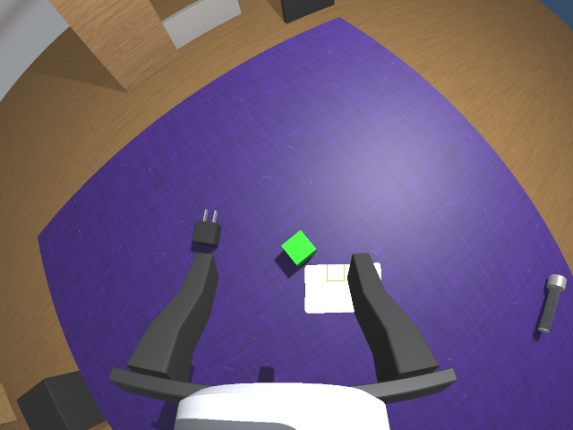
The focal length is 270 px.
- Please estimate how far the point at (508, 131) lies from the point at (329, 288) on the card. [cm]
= 160.8
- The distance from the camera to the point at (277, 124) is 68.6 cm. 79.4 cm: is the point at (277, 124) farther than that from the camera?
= No.
